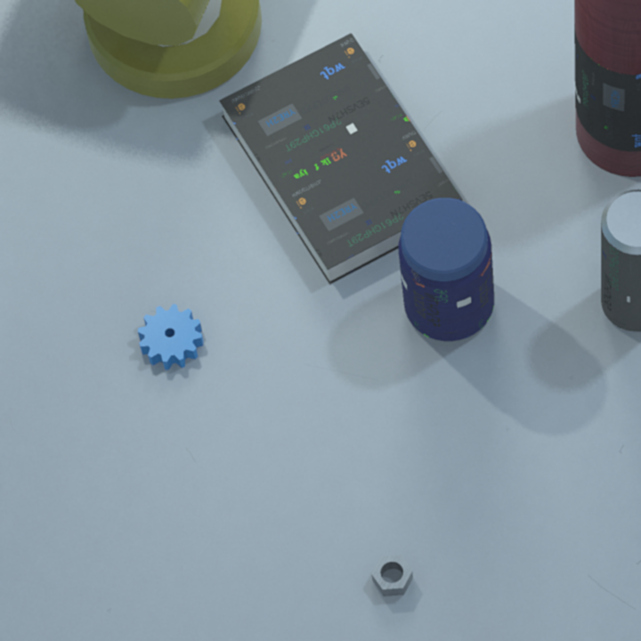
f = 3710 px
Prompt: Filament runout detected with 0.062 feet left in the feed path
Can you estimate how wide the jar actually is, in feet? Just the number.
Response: 0.2

